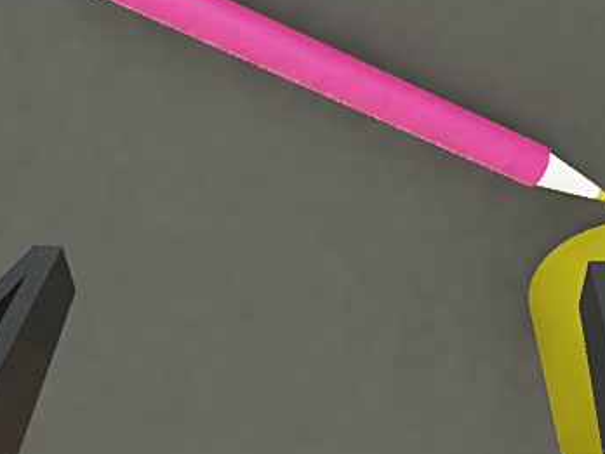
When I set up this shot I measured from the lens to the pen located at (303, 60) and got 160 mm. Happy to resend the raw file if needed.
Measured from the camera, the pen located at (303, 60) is 160 mm away.
